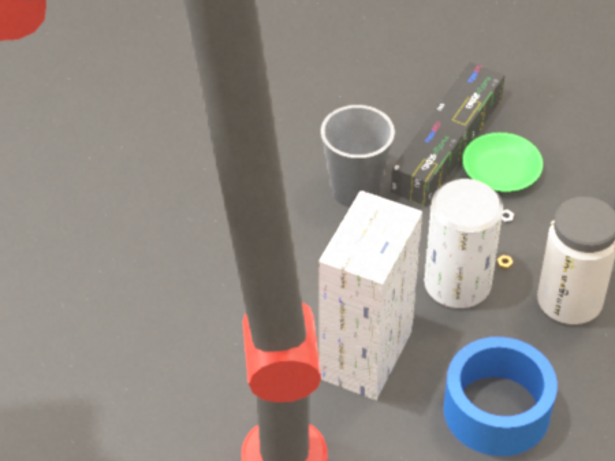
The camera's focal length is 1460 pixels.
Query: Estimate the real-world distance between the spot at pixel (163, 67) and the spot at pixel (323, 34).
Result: approx 0.189 m
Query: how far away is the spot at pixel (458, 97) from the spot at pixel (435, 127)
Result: 0.053 m or so.
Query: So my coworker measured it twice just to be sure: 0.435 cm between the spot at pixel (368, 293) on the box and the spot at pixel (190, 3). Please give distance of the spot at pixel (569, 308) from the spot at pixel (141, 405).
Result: Somewhere around 0.415 m.
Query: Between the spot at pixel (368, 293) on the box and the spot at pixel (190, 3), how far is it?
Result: Roughly 0.435 m. The 0.435 cm figure must have the wrong number or unit.
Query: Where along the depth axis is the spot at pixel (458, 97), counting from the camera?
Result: 1.564 m from the camera.
